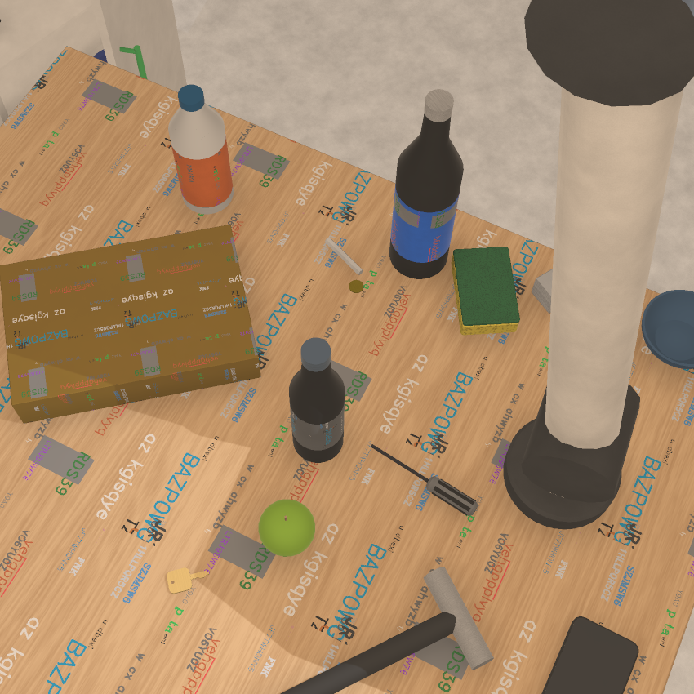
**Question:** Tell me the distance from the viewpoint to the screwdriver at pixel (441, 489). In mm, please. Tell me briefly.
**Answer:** In camera coordinates, the screwdriver at pixel (441, 489) has a depth of 1223 millimetres.

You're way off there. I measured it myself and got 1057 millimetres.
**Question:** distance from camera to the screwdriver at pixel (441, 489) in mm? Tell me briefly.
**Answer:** Along the camera's viewing axis, the screwdriver at pixel (441, 489) is 1057 millimetres out.

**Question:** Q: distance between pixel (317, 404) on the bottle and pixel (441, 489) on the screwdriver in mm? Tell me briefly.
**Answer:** Straight-line distance, pixel (317, 404) on the bottle to pixel (441, 489) on the screwdriver: 174 millimetres.

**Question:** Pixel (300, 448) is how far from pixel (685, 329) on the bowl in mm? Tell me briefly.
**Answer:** The 3D distance between pixel (685, 329) on the bowl and pixel (300, 448) comes to 439 millimetres.

